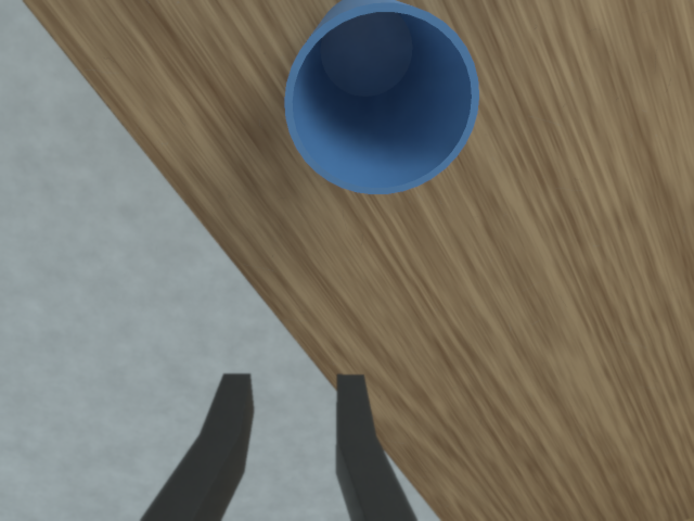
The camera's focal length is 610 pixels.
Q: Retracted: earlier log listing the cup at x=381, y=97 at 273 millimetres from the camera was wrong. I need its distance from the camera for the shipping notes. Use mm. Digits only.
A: 313
